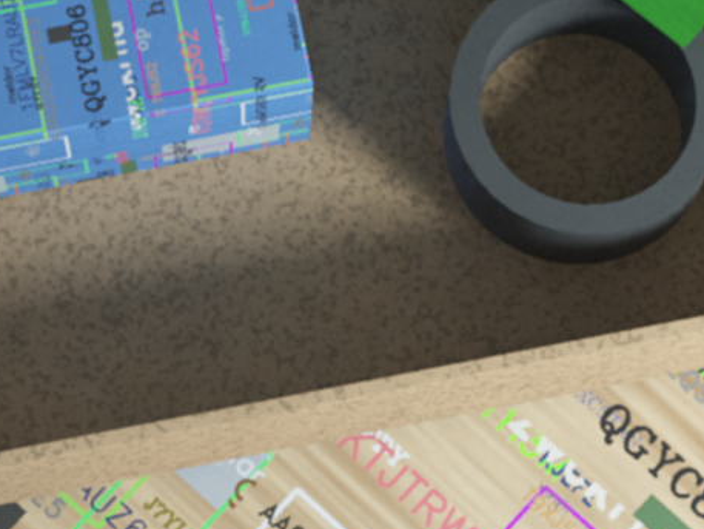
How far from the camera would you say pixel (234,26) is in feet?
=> 4.1 feet or so.
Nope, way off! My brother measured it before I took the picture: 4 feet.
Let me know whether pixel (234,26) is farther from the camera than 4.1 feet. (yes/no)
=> no
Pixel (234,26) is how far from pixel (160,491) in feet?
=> 0.5 feet
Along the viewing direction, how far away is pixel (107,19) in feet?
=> The camera is 4 feet from pixel (107,19).
